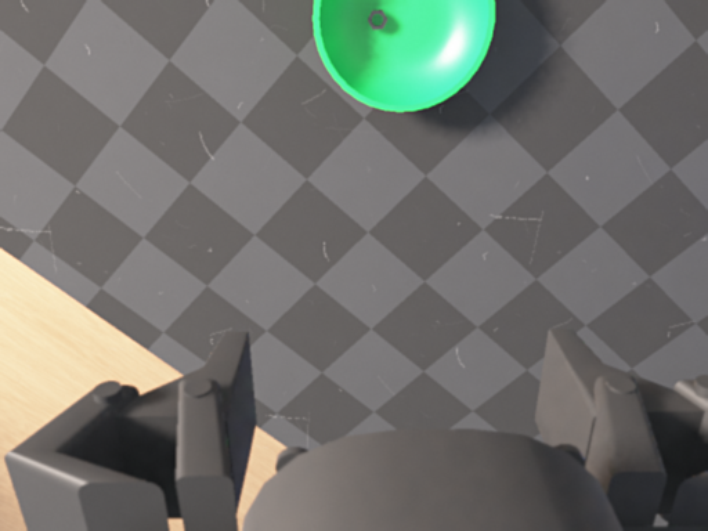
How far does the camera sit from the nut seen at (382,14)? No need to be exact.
34 cm
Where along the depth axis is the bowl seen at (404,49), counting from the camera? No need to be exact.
35 cm
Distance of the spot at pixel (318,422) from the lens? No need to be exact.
49 cm
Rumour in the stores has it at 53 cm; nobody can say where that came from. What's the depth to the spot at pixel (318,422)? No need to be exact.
49 cm
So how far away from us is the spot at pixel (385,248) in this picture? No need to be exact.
42 cm
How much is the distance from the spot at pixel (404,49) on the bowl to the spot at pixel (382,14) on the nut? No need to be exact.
2 cm
